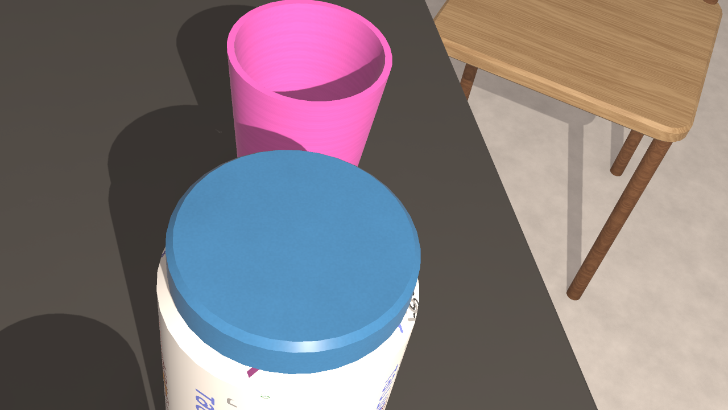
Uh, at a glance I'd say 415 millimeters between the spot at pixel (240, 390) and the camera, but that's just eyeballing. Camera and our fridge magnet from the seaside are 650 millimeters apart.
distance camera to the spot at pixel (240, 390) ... 224 millimeters
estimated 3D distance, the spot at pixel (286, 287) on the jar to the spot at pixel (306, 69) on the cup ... 189 millimeters
